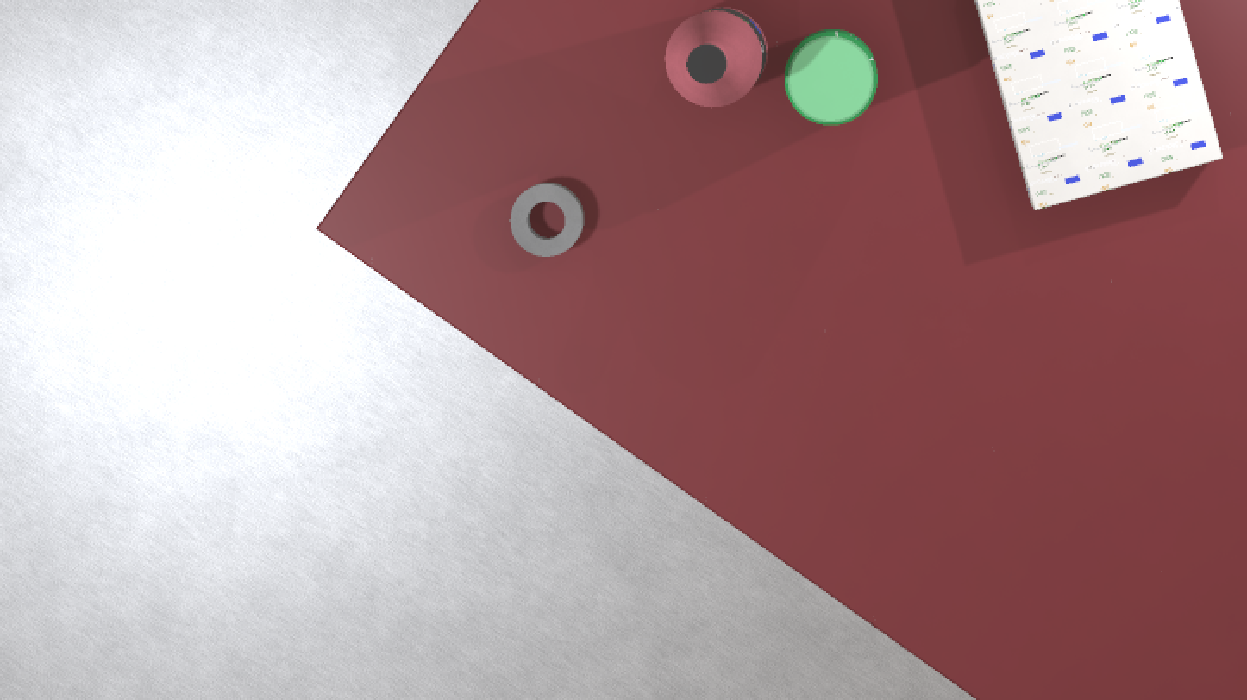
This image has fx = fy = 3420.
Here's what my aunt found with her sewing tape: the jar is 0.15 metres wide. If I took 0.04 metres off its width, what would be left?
0.11 metres
